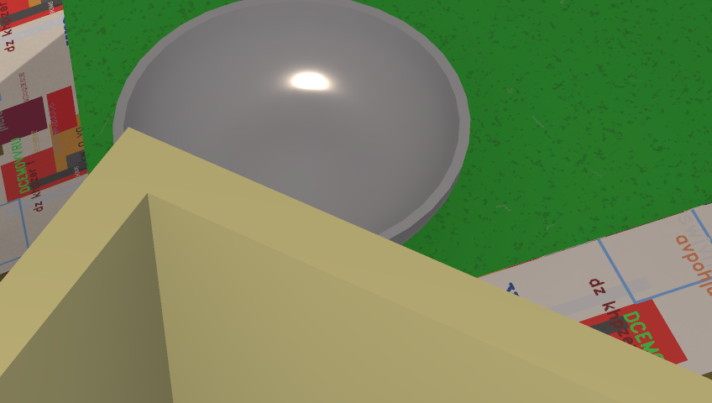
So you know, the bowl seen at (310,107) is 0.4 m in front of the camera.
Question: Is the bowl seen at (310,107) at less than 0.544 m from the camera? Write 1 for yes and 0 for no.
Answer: 1

